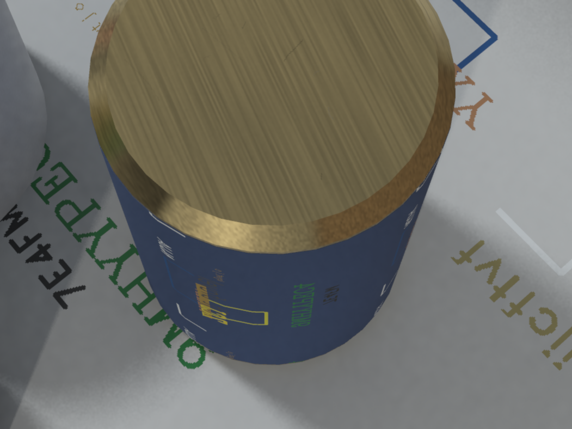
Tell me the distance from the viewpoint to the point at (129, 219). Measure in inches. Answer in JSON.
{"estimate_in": 9.8}
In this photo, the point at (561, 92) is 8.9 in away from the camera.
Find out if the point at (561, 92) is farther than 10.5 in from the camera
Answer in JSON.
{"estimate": false}
